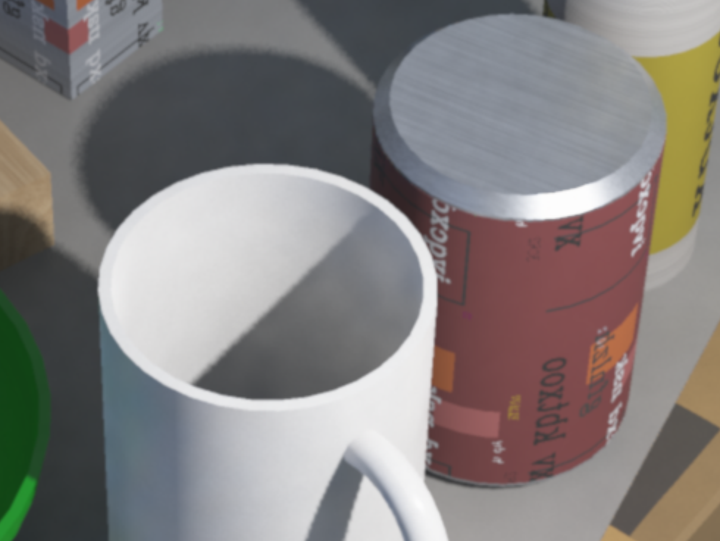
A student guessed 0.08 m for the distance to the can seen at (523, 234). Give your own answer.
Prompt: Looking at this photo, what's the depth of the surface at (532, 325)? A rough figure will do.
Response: 0.83 m.

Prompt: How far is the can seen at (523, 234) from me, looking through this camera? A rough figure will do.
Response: 0.8 m.

